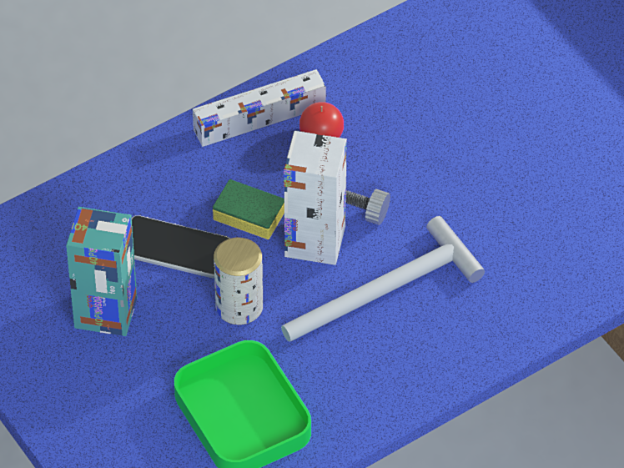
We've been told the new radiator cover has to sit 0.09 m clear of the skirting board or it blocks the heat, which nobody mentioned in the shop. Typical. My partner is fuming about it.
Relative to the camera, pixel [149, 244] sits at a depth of 4.43 m.
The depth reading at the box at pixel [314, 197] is 4.31 m.
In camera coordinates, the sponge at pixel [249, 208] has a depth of 4.44 m.
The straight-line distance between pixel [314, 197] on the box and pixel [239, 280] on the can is 0.16 m.
